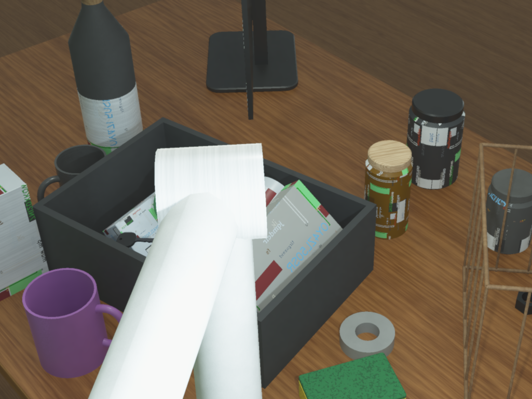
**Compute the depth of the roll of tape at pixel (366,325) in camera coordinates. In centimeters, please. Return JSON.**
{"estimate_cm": 118.4}

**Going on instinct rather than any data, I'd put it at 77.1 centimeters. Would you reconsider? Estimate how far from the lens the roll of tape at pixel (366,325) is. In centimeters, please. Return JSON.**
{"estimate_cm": 118.4}

